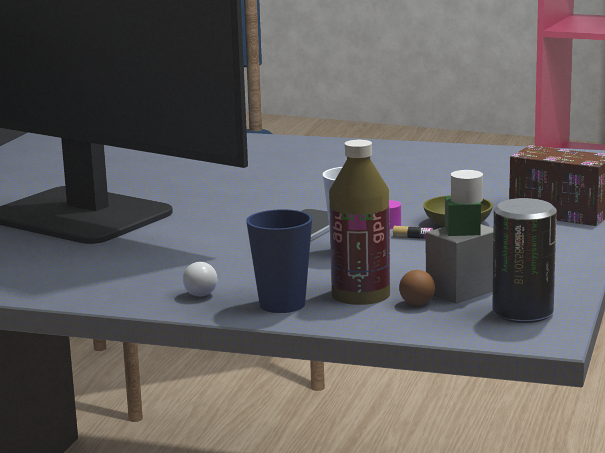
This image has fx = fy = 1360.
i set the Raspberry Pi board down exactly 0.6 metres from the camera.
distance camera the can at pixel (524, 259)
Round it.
Estimated at 1.4 metres.
